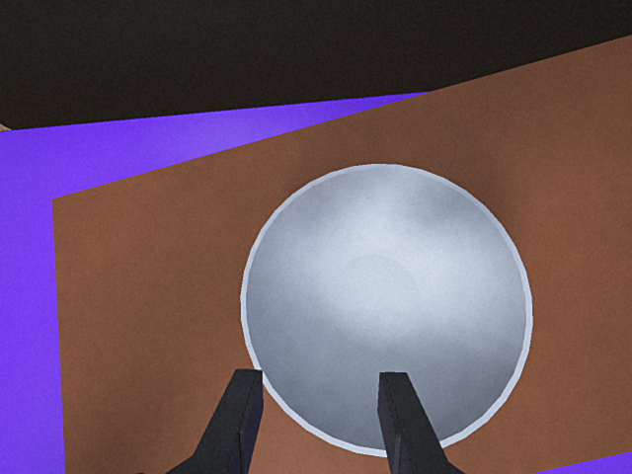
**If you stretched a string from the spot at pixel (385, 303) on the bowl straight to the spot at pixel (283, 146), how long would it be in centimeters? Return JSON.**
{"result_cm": 14.4}

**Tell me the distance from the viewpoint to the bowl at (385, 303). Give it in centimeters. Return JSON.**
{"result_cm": 22.3}

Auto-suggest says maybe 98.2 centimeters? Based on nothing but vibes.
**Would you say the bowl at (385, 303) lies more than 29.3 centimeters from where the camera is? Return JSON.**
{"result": false}

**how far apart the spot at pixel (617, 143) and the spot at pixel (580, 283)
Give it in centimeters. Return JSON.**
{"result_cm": 10.8}

